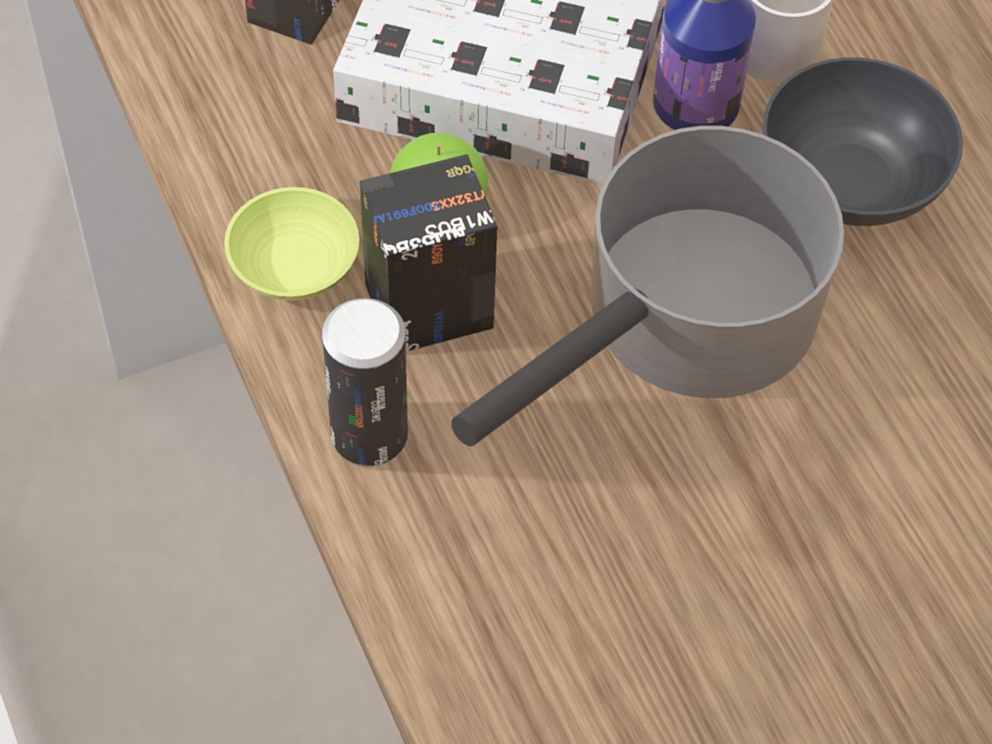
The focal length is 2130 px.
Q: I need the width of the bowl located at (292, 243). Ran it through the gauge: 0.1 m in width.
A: 0.1 m
